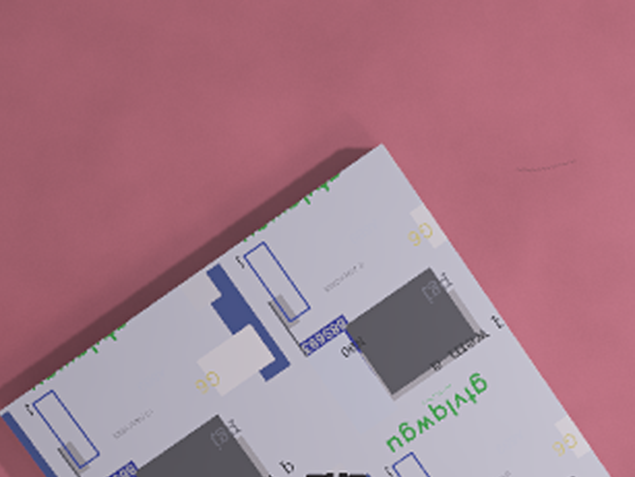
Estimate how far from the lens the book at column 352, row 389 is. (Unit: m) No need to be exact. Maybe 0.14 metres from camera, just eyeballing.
about 0.28 metres
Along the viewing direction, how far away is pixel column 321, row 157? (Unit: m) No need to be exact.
about 0.29 metres
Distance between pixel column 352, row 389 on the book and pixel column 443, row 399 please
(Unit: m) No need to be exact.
about 0.03 metres
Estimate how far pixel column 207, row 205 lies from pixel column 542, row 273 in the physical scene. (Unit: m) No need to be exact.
about 0.13 metres
